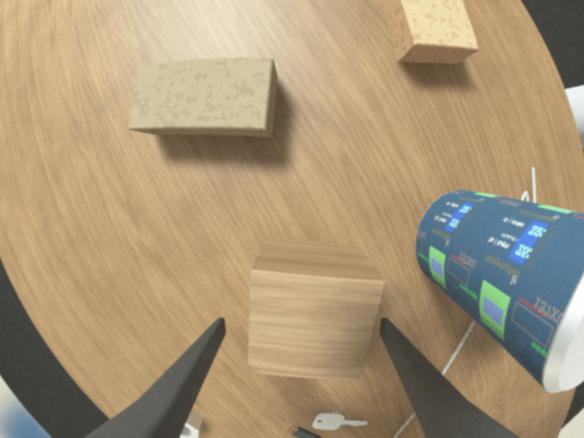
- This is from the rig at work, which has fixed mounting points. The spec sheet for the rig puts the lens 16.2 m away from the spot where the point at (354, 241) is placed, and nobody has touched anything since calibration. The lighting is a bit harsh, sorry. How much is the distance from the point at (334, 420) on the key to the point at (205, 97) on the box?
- 25.7 centimetres
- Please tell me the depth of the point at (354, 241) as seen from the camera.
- About 16.2 centimetres, going by the photo. Is 16.2 m a typo?
